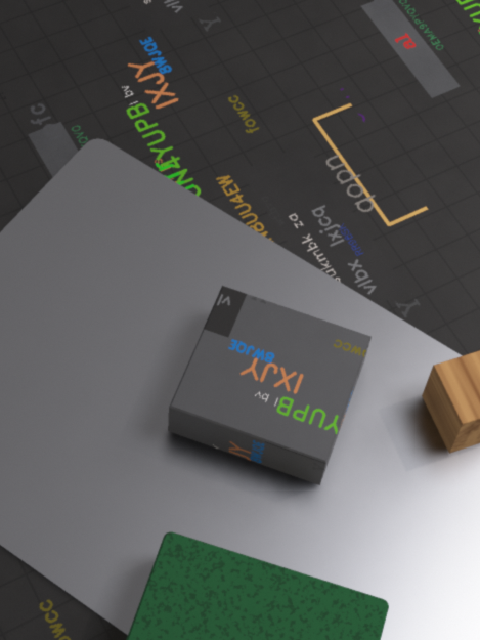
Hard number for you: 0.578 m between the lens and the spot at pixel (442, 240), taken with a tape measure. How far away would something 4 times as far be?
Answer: 2.312 m
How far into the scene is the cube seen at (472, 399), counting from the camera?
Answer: 0.512 m
